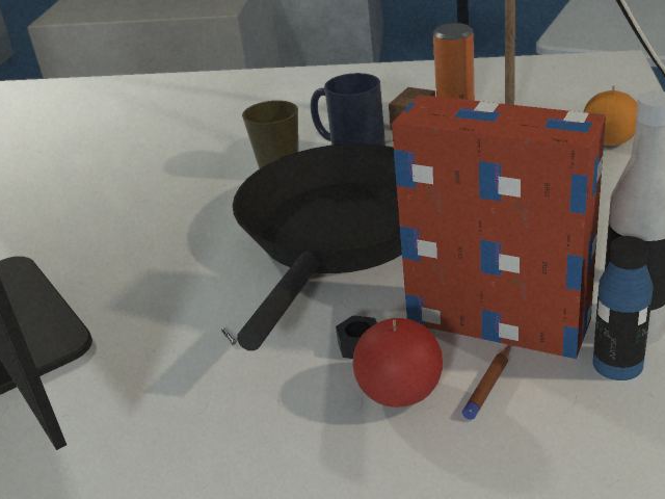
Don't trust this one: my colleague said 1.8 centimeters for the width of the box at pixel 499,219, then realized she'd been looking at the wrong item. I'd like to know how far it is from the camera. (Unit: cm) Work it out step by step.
Real size ≈ 17.2 cm
Edge pixels: (399, 219), (596, 233)
Size in pixels = √((596 − 399)² + (233 − 219)²) = 197 px
Focal length ≈ 860 px
Depth = focal length × real size ÷ size in pixels = 860 × 17.2 ÷ 197 = 75.1 cm
